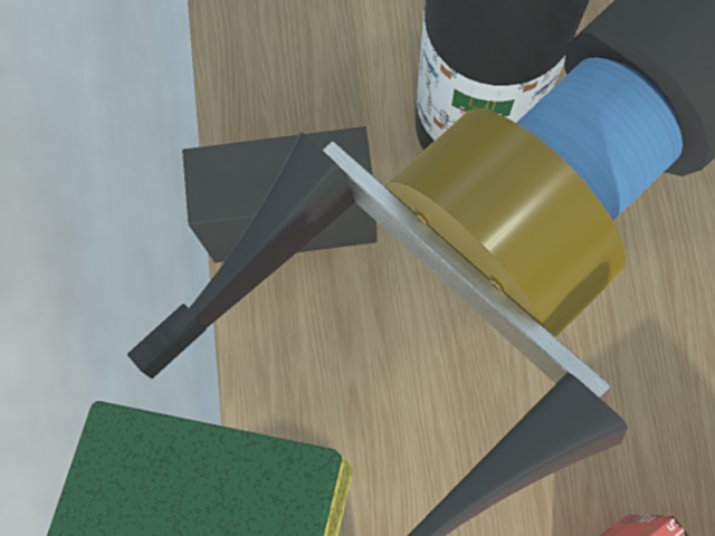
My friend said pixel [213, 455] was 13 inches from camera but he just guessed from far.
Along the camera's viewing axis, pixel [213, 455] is 11 inches out.
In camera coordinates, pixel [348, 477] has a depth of 12 inches.
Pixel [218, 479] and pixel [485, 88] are 13 inches apart.
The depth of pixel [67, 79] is 26 inches.
